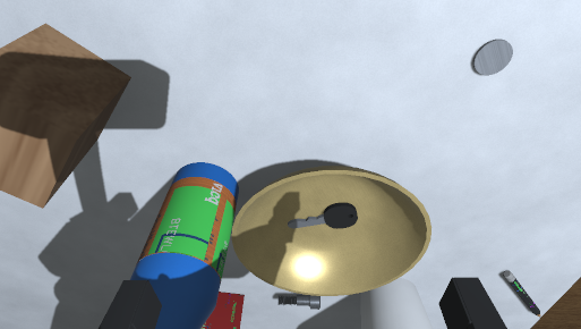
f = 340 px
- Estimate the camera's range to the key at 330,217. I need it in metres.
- 0.251 meters
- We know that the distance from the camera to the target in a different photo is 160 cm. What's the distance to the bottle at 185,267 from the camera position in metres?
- 0.17 meters
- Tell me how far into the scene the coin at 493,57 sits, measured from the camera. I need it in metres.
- 0.179 meters
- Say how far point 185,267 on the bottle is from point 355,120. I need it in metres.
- 0.127 meters
